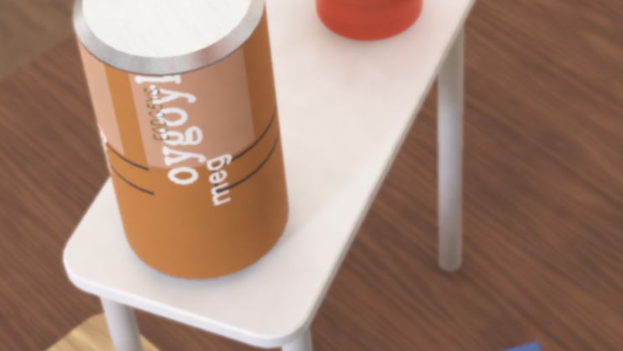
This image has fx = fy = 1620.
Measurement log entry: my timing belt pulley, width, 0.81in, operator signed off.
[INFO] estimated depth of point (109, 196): 25.9in
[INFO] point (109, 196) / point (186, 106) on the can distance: 4.8in
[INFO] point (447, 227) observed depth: 33.3in
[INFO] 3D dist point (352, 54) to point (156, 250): 5.5in
